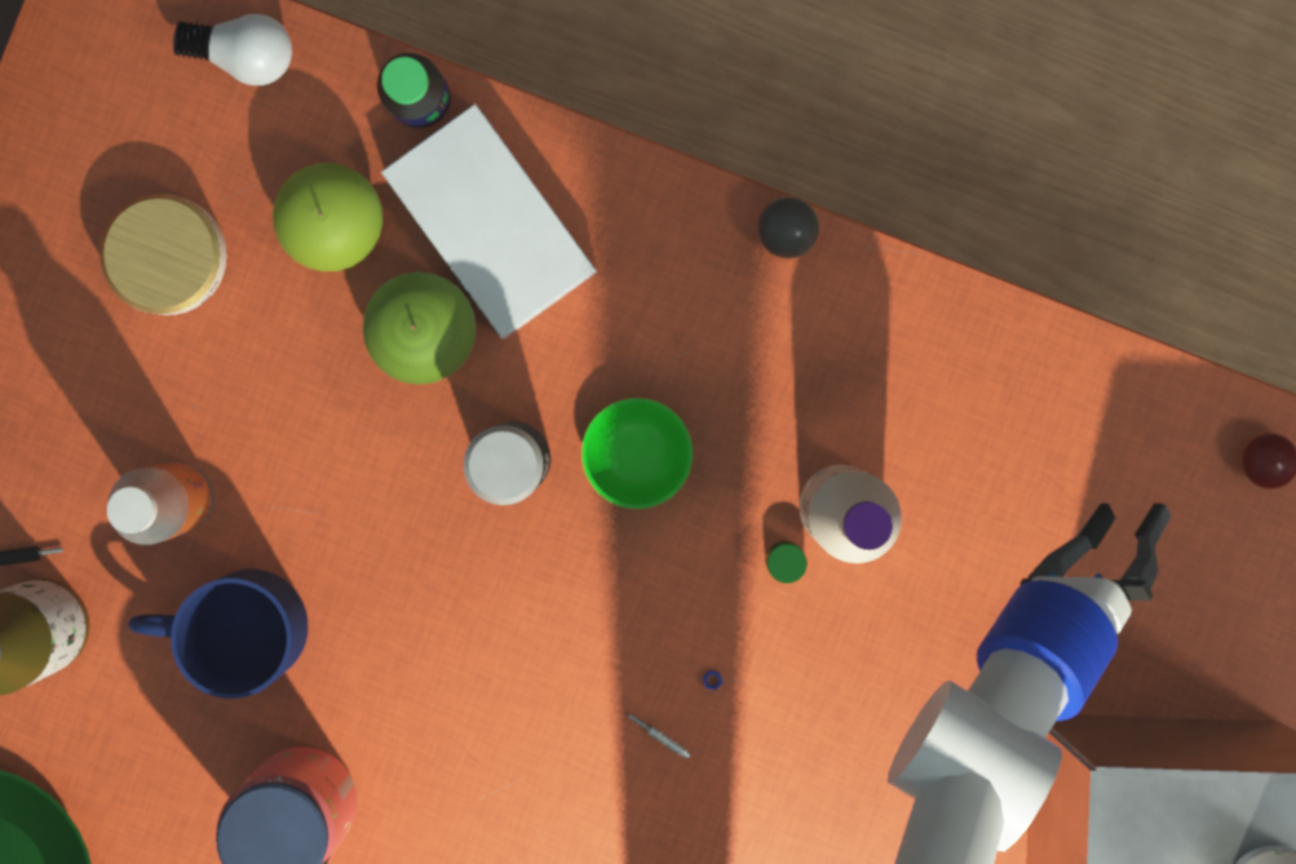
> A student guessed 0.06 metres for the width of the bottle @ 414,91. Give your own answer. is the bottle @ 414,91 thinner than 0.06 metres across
Yes
